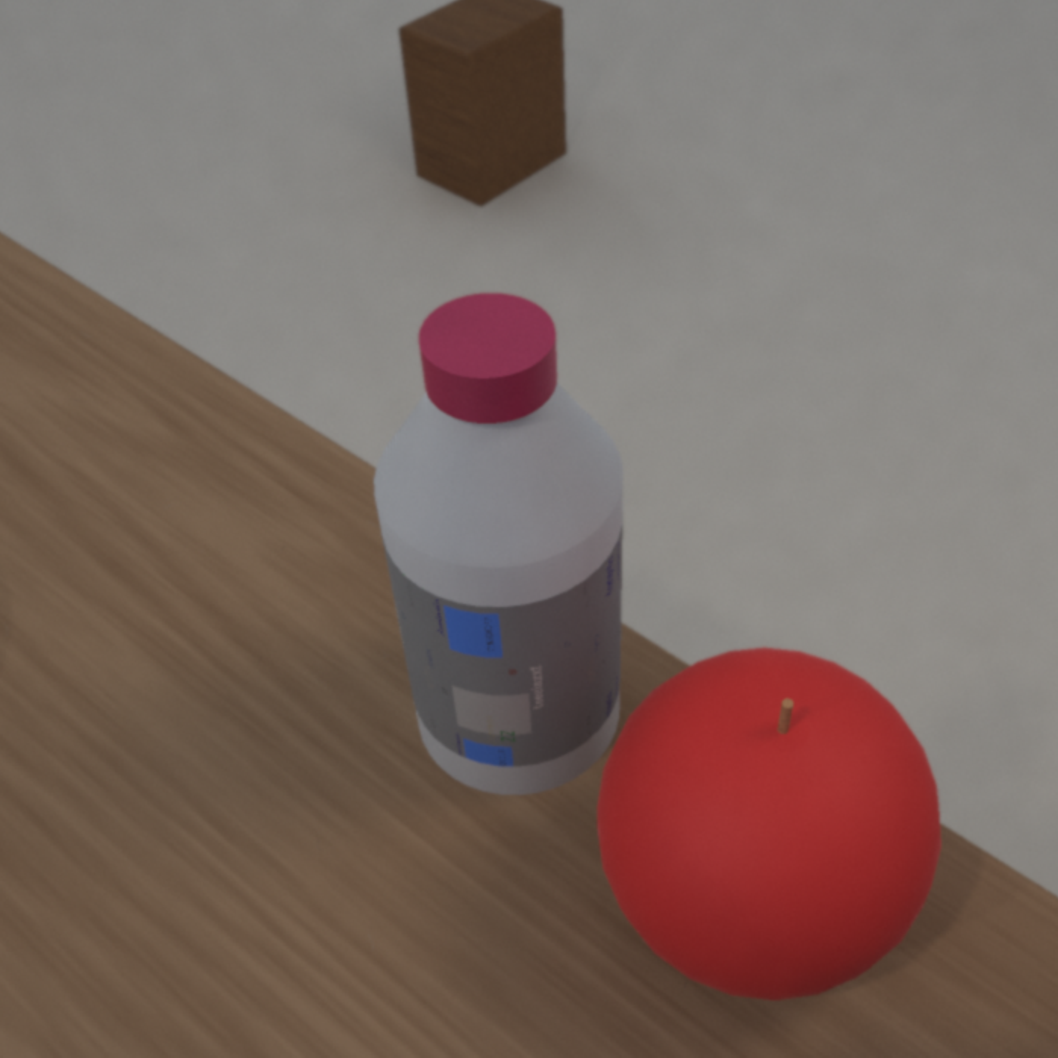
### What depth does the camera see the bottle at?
0.283 m

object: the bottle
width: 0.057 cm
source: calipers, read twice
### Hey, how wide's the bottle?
Roughly 0.057 m. The 0.057 cm figure must have the wrong number or unit.

